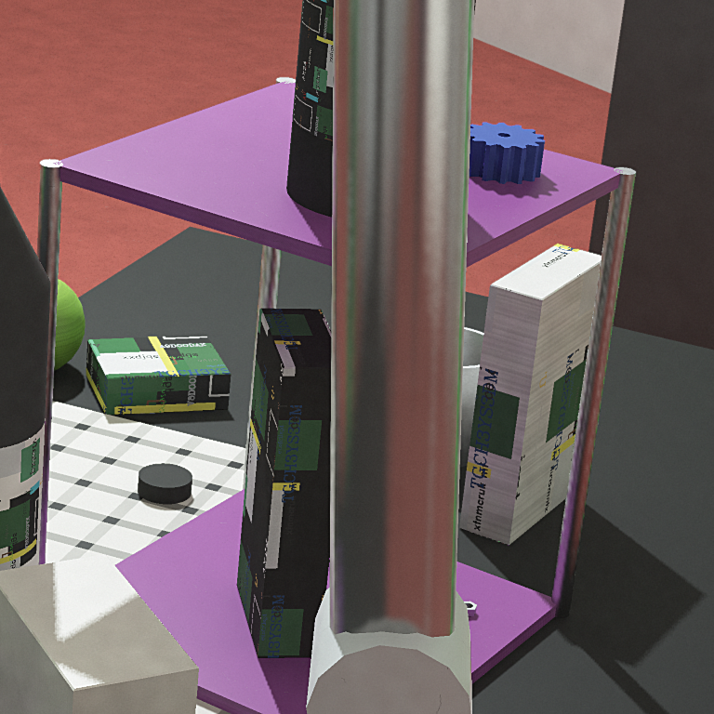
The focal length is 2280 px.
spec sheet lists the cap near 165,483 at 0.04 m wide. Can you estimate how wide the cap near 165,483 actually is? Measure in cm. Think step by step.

Real span ≈ 4.0 cm (your figure)
Answer: 4.0 cm
